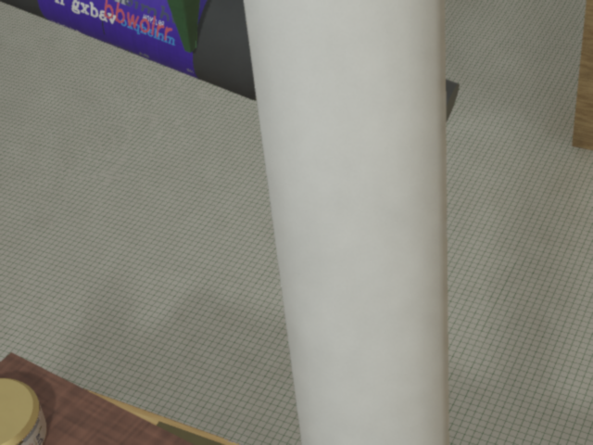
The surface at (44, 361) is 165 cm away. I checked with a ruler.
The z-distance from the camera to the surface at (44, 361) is 165 cm.
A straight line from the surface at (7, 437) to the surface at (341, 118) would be 47 cm long.
